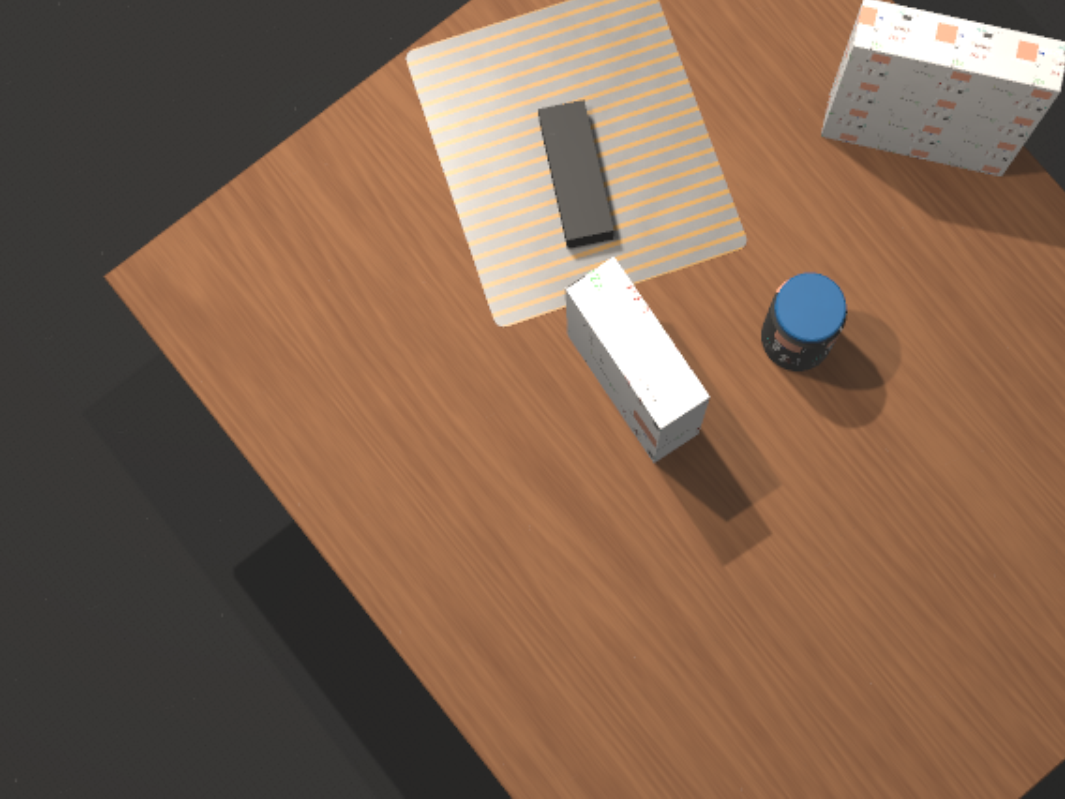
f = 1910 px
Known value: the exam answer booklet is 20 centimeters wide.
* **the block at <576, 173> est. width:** 5 centimeters.
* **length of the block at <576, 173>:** 16 centimeters.
